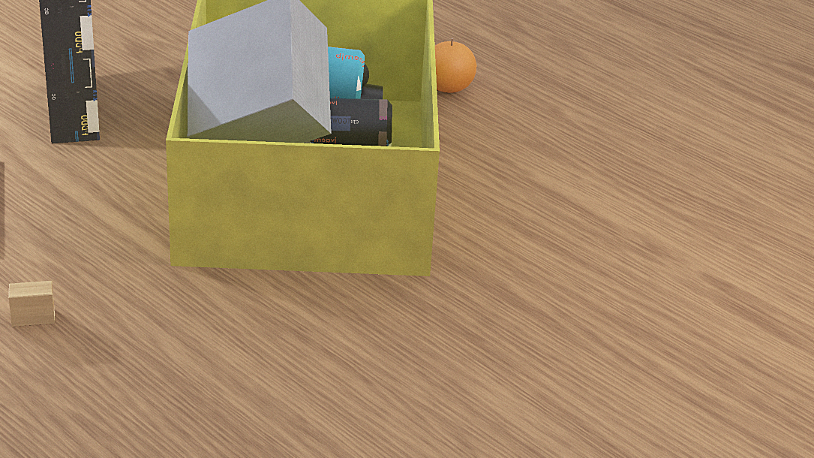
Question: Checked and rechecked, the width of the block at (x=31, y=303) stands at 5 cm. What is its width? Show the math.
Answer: Actual size ≈ 5.0 cm (as stated)
There's nothing to calculate: the width is 5.0 cm.
